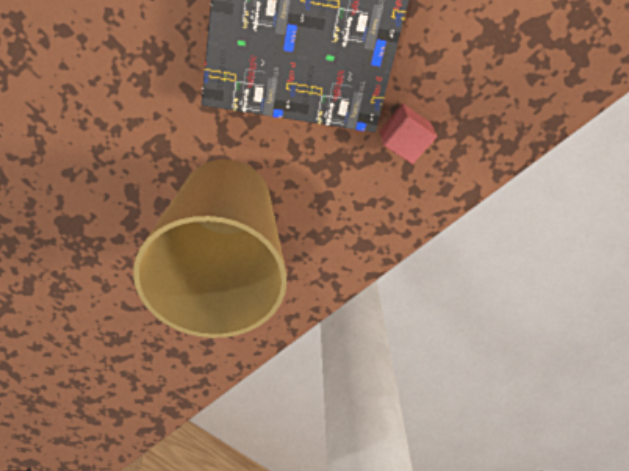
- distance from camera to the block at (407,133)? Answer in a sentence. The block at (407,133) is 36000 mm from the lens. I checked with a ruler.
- It looks closer to 379 mm, so I'd double-check that 36000 mm.
